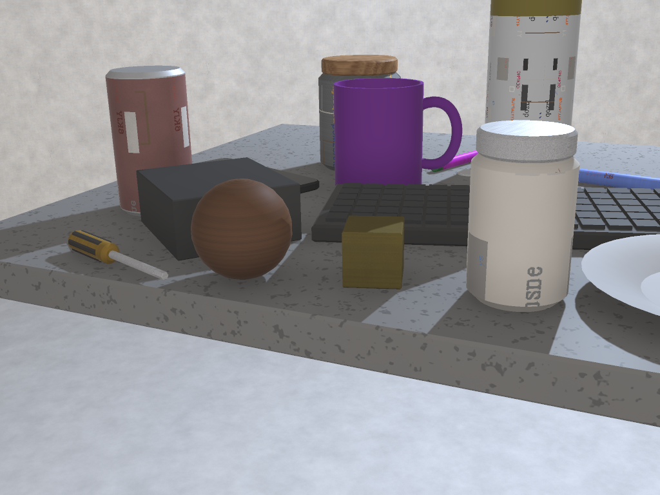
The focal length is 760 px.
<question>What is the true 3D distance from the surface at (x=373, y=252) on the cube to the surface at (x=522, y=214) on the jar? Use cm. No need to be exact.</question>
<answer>10</answer>
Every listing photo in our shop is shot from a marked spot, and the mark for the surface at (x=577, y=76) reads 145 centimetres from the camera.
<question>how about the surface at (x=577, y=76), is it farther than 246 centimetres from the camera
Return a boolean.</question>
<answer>False</answer>
